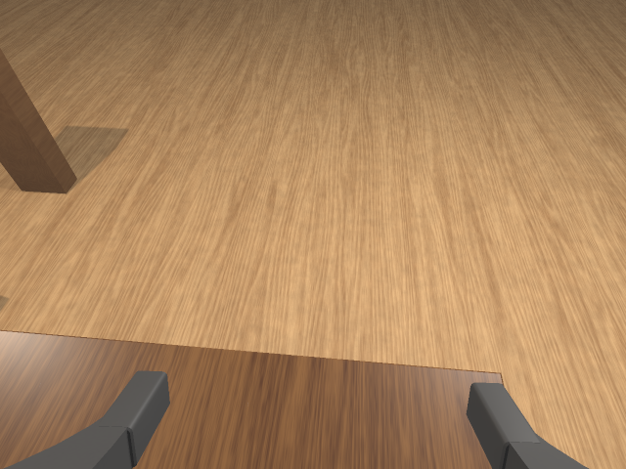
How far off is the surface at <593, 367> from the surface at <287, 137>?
Straight line: 170 centimetres.
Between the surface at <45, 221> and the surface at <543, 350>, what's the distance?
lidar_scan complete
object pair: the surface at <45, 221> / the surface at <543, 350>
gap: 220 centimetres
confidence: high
Based on your figure, 220 centimetres.
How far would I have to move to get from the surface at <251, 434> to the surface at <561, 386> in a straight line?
It comes to 138.4 centimetres.
